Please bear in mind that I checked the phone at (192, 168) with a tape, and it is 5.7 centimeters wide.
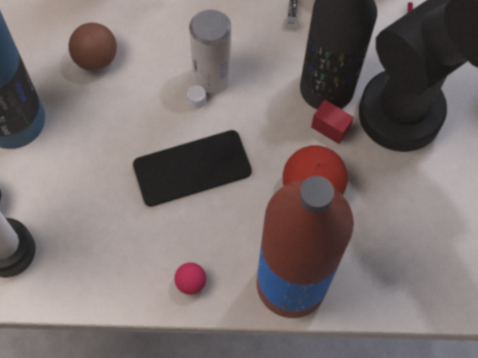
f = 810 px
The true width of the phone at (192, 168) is 5.7 centimeters.
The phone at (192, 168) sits 85.9 centimeters from the camera.
